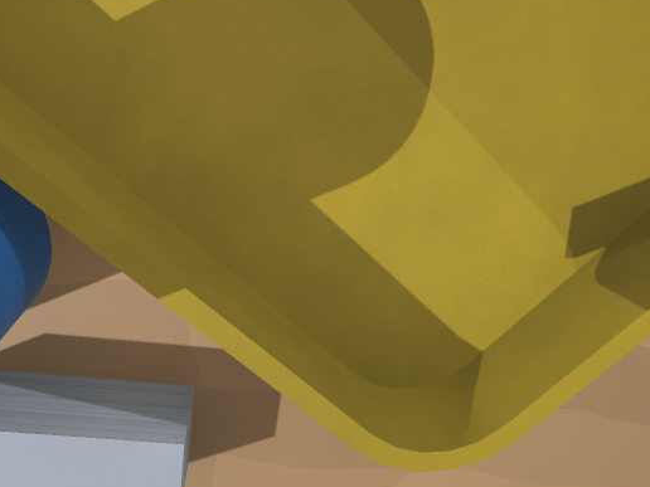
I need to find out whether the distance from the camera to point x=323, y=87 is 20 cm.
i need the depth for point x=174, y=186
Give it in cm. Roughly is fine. 19
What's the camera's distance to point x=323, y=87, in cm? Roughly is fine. 18
